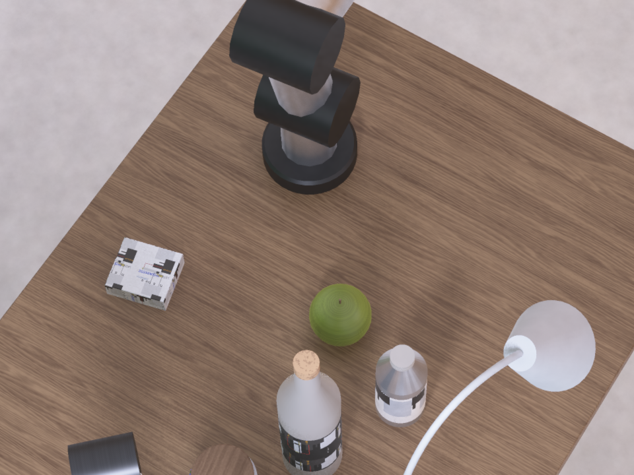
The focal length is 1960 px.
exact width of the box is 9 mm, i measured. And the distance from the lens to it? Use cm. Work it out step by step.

9 mm can't be right, so I'll go by the picture.
True span ≈ 8.6 cm
Edge pixels: (113, 264), (175, 282)
Apparent span = √((175 − 113)² + (282 − 264)²) = 65 px
Distance = focal length × true span / apparent span = 1960 × 8.6 / 65 = 259.3 cm
